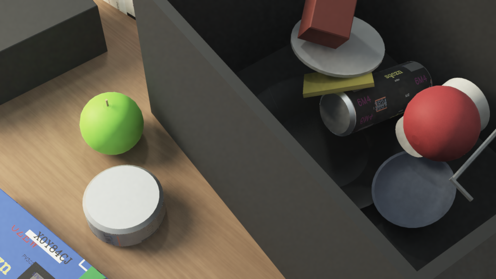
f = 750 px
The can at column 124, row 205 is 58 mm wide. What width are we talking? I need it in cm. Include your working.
Real span = 5.8 cm (given)
So the width is 5.8 cm.
